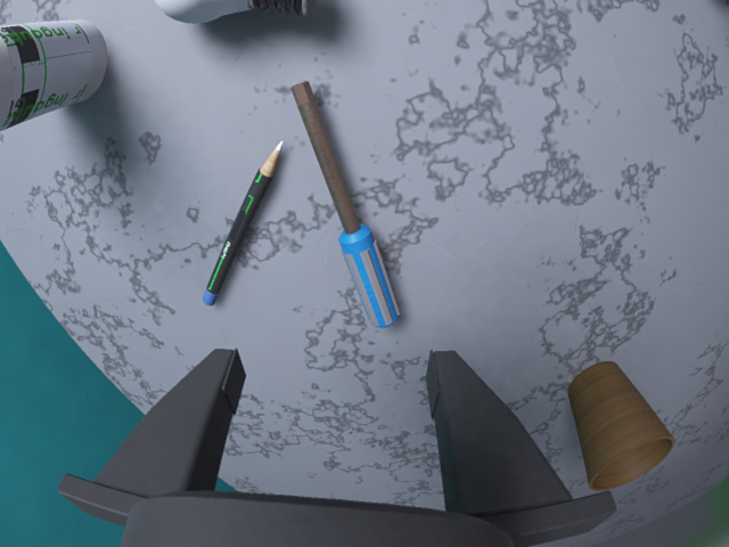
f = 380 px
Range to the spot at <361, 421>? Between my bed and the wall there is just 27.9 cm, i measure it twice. About 31.9 cm.
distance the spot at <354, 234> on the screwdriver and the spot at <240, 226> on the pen They're about 6.6 cm apart.
